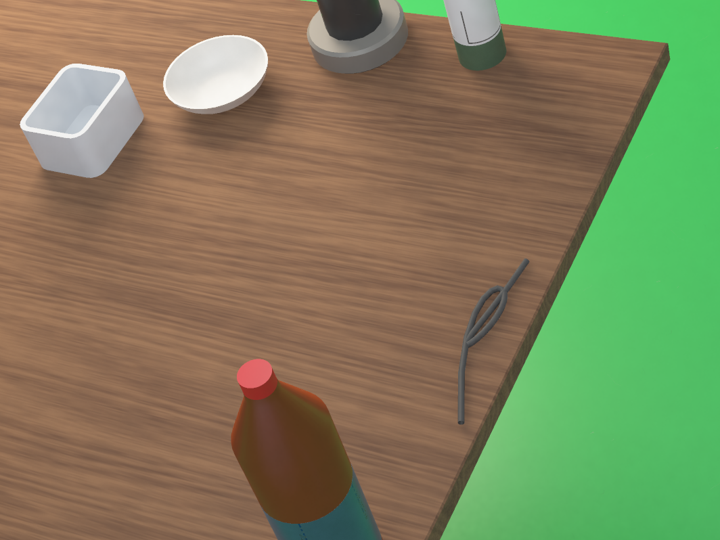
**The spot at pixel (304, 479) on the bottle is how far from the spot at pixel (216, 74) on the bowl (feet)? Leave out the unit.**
2.8

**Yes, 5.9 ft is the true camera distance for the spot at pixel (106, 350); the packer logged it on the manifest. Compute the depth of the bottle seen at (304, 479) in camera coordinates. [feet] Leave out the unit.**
4.4

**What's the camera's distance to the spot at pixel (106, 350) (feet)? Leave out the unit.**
5.9

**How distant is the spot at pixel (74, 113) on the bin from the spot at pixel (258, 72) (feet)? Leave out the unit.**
0.8

